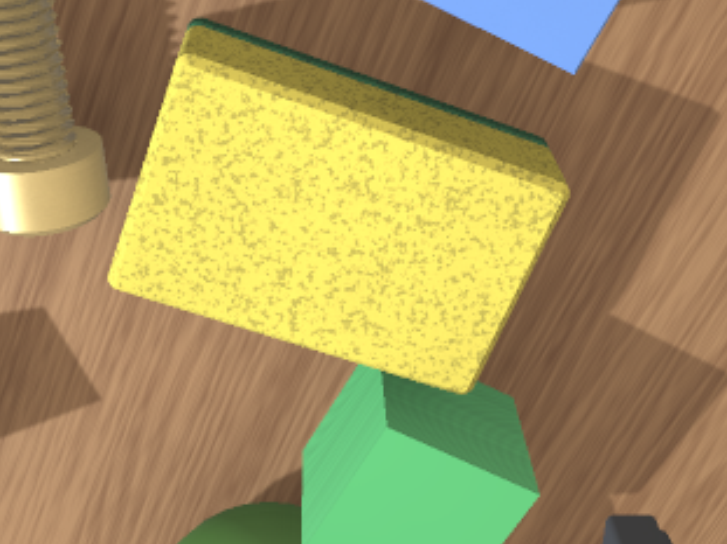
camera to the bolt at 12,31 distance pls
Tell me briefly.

Estimated at 254 millimetres.

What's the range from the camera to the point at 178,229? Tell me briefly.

Around 268 millimetres.

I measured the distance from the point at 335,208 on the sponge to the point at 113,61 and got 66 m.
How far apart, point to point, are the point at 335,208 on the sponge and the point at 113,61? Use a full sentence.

It looks closer to 66 millimetres, so I'd double-check that 66 m.

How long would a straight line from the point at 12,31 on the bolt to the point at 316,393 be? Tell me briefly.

Straight line: 129 millimetres.

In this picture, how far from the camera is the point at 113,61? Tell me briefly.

I'd say 282 millimetres.

